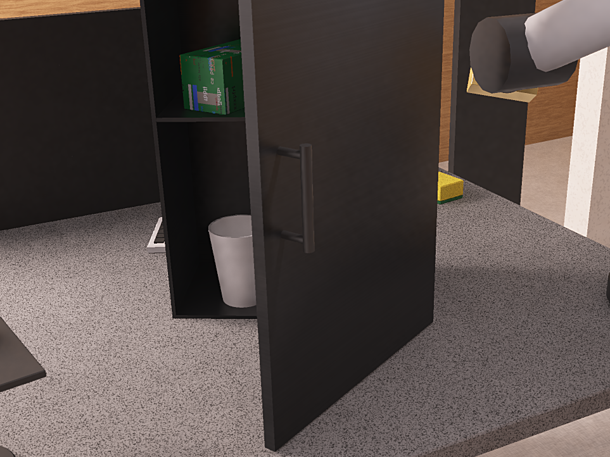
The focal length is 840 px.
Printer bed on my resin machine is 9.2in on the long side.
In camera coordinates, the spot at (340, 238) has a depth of 35.1in.
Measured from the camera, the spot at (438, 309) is 45.8in away.
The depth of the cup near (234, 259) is 44.8in.
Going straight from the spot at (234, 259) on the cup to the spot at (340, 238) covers 11.1in.
